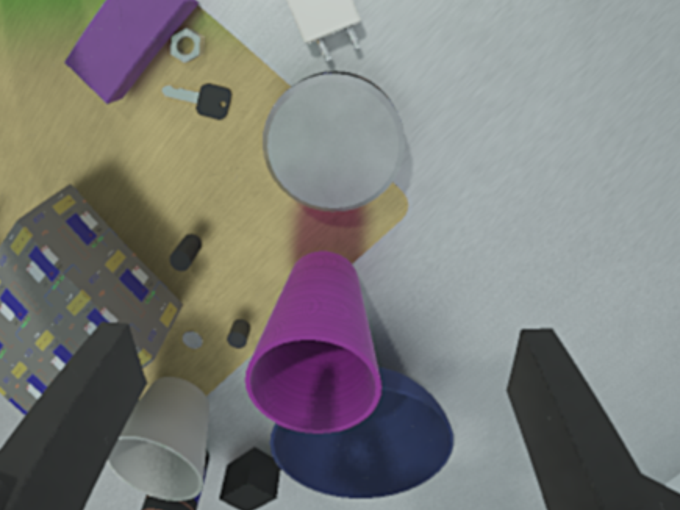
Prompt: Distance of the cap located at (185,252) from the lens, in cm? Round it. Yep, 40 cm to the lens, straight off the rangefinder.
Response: 40 cm

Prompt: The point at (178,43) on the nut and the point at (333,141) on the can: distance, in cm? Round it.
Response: 16 cm

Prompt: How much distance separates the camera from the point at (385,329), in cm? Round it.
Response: 48 cm

